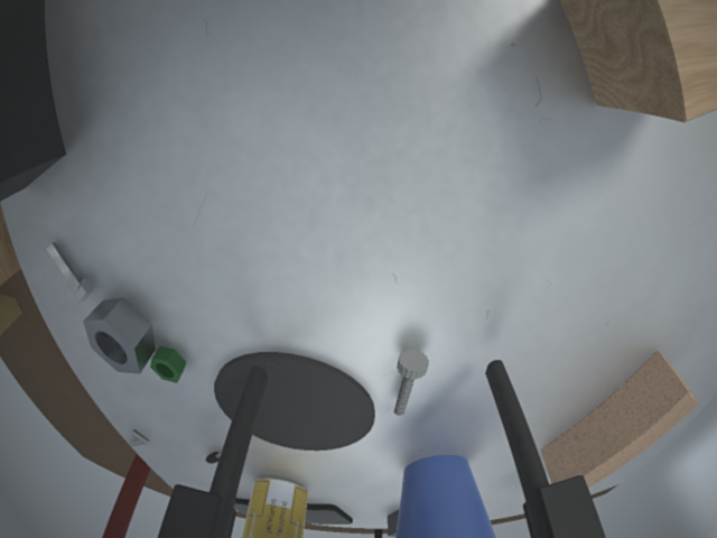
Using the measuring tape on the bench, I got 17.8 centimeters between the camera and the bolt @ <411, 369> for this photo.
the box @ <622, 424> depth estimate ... 19.9 centimeters
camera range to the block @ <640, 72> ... 6.9 centimeters
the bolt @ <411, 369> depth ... 17.8 centimeters
